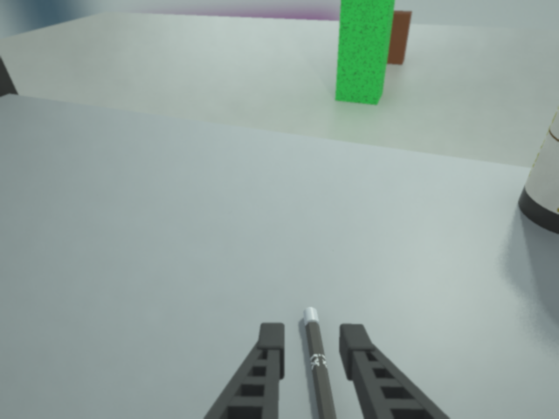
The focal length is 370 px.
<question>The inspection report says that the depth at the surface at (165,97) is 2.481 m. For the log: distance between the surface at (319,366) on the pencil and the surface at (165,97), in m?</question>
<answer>2.566</answer>
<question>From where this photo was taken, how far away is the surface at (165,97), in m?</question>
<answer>2.481</answer>
